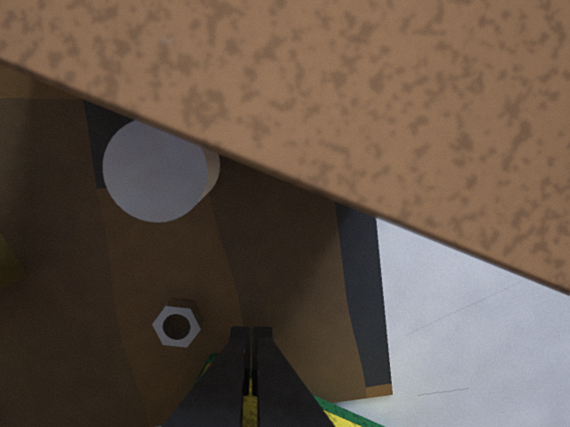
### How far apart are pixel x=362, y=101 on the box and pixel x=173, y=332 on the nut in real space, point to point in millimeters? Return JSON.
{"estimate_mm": 129}

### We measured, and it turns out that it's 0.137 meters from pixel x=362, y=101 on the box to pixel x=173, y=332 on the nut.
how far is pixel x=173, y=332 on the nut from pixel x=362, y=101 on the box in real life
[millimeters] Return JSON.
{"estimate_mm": 137}

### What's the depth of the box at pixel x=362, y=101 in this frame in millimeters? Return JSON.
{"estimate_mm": 44}

